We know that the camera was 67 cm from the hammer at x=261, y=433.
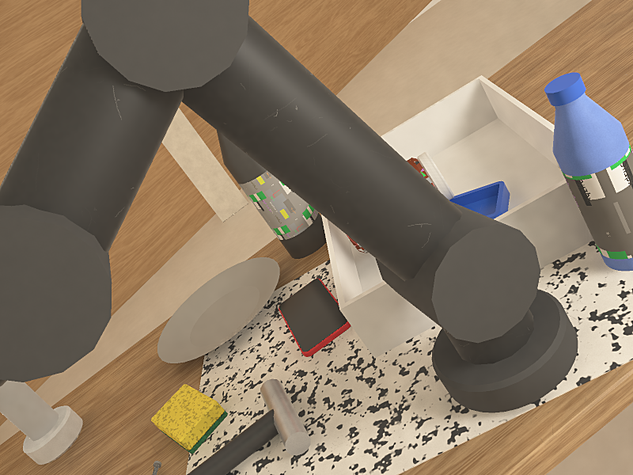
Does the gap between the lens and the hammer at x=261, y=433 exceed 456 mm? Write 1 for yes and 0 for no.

1

